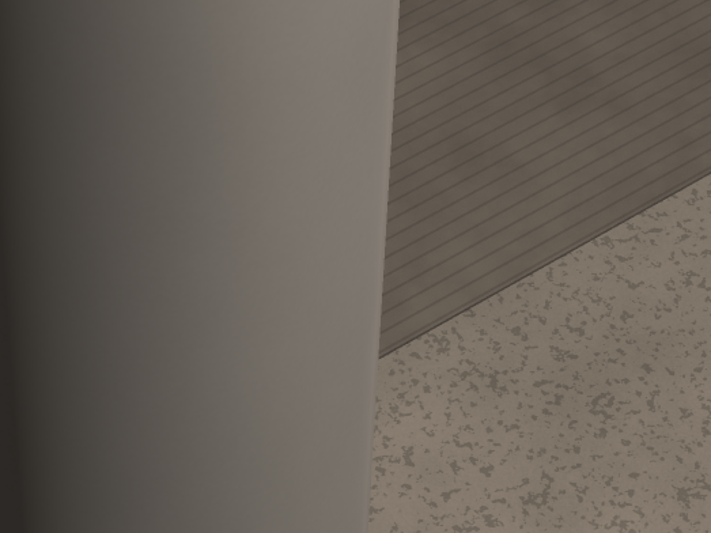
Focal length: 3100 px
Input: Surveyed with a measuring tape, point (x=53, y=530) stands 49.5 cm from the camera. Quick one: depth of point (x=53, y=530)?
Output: 49.5 cm
